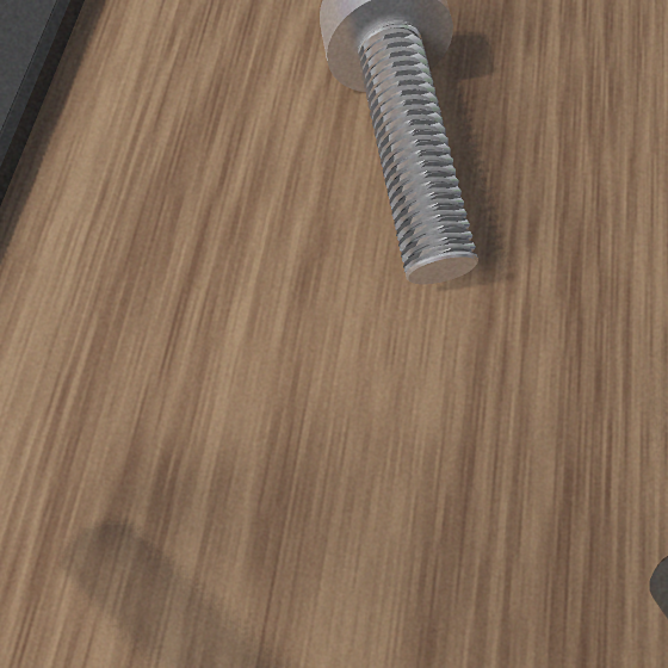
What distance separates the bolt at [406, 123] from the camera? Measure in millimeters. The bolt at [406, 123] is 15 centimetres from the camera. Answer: 150 mm
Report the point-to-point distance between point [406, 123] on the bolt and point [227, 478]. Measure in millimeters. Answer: 111 mm
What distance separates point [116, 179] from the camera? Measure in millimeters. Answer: 170 mm
